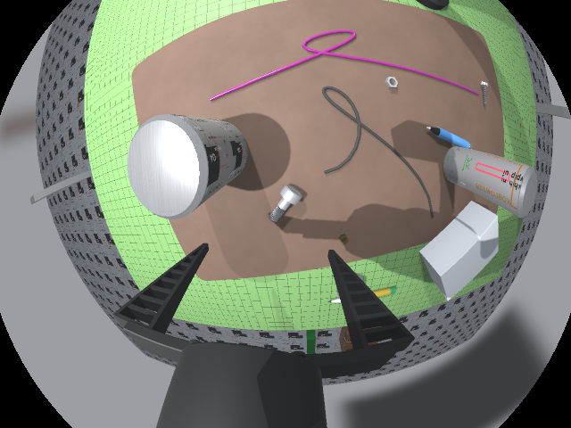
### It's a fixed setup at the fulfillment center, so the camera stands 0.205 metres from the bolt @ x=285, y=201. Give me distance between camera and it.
0.205 metres

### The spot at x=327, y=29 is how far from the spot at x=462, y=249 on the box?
Around 0.33 metres

